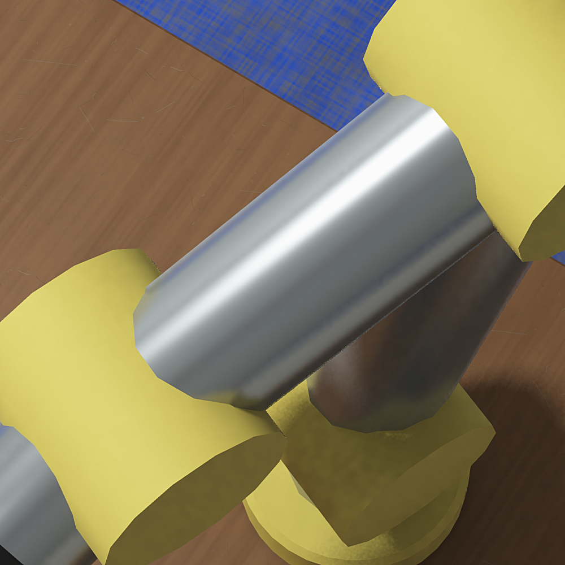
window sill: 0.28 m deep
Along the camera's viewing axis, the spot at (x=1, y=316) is 1.31 m out.
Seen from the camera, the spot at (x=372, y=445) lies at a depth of 1.12 m.
